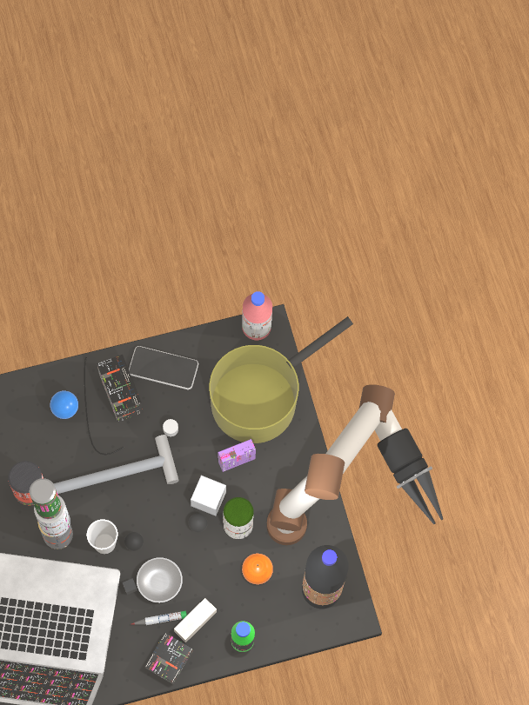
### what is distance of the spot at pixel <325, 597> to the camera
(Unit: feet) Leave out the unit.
12

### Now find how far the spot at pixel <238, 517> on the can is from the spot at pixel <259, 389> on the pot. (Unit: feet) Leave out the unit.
1.2

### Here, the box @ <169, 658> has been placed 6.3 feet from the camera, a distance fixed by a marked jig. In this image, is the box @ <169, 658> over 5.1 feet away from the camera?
yes

